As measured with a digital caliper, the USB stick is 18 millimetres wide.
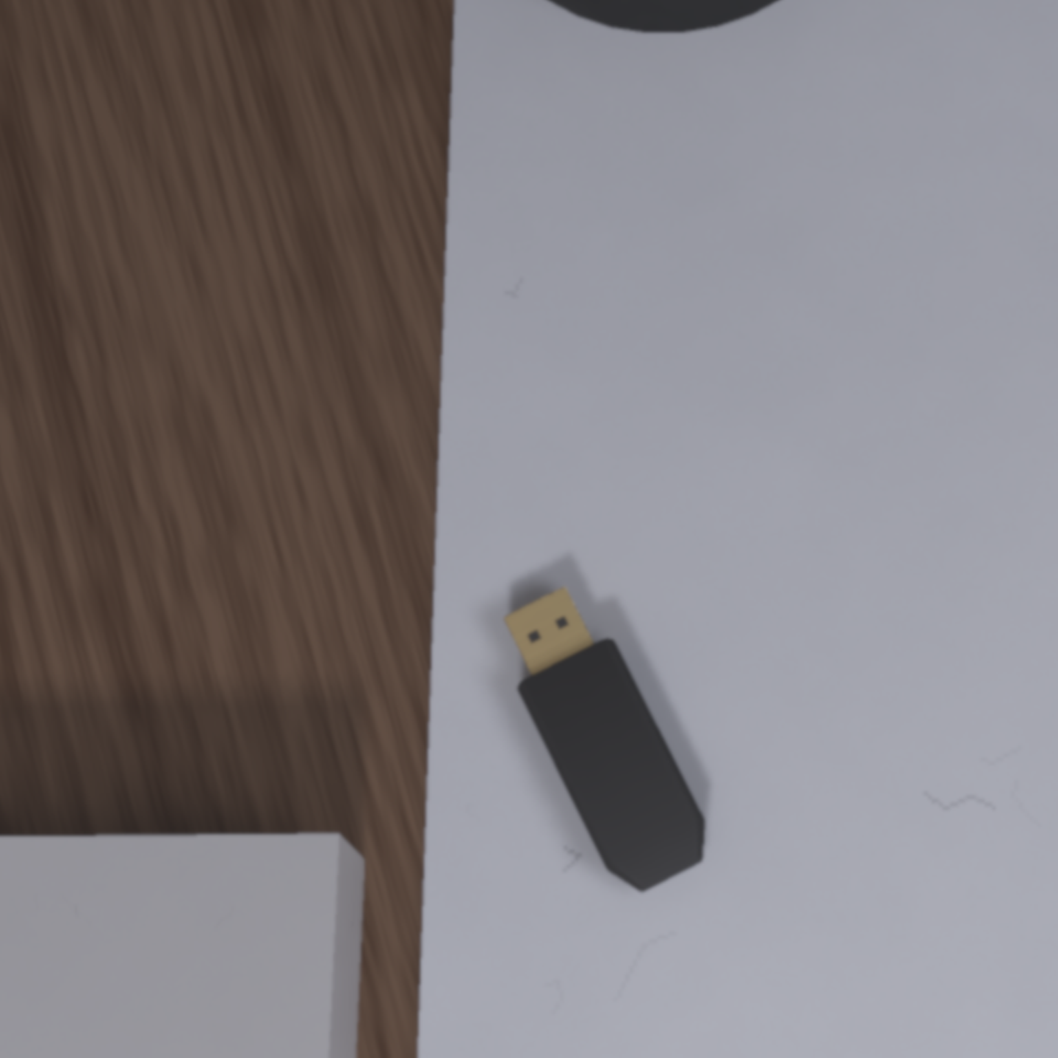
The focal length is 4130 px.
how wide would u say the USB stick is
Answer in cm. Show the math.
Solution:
Actual size = 1.8 cm (as stated)
So the width is 1.8 cm.
